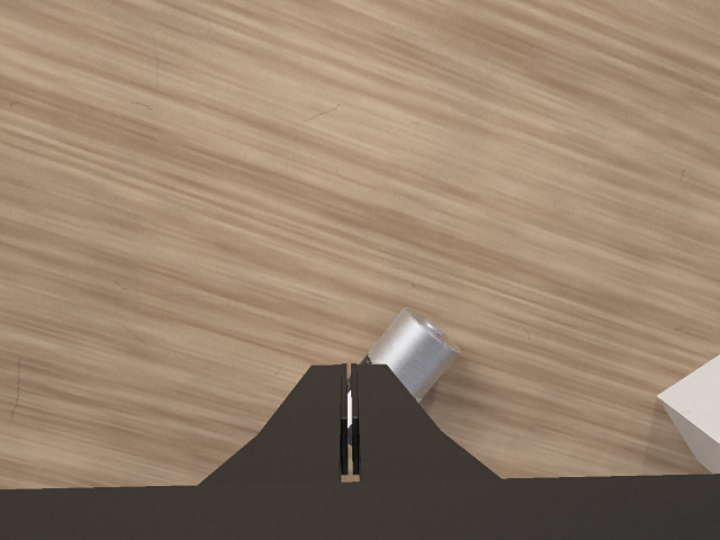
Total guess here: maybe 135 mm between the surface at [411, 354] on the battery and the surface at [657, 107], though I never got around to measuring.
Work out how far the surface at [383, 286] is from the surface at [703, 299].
About 129 mm.
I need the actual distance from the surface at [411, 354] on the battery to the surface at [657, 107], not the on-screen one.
About 128 mm.
